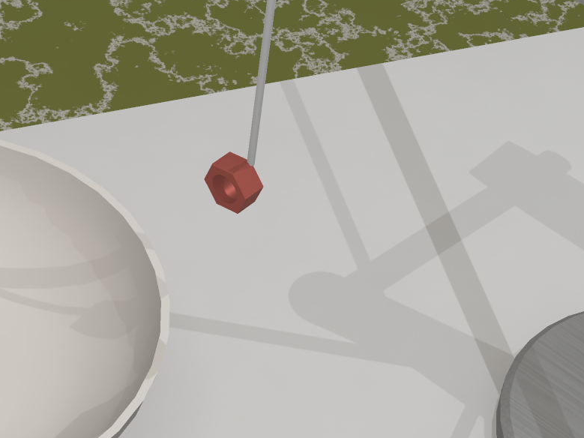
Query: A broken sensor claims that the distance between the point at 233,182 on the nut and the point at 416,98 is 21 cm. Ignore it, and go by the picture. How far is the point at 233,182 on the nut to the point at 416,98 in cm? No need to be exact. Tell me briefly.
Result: Approximately 23 cm.
